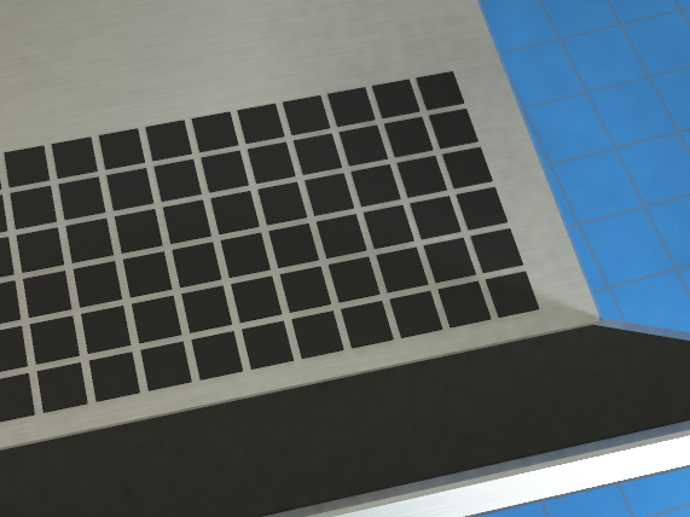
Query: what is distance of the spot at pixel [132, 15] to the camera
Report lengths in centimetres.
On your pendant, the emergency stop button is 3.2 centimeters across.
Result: 50.7 centimeters
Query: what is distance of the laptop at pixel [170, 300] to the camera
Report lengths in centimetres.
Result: 44.8 centimeters
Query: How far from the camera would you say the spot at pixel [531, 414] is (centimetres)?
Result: 30.6 centimeters
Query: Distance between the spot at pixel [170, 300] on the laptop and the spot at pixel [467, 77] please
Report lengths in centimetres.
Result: 15.8 centimeters
